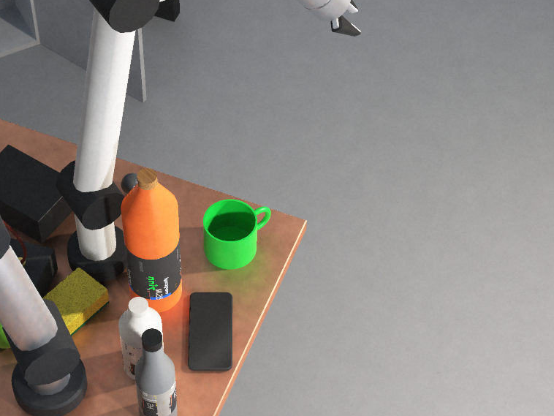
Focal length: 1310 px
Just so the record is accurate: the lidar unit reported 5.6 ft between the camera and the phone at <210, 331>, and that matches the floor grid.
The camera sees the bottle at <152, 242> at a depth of 5.3 ft.
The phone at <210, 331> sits 5.6 ft from the camera.
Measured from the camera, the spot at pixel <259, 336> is 8 ft away.
